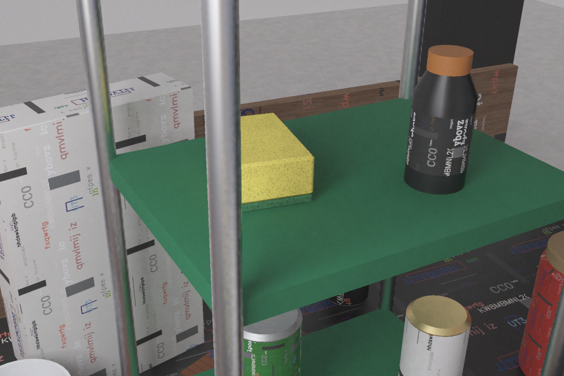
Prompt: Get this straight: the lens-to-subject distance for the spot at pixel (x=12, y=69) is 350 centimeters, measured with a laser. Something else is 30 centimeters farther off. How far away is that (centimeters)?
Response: 380 centimeters

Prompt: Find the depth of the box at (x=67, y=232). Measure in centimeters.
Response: 51 centimeters

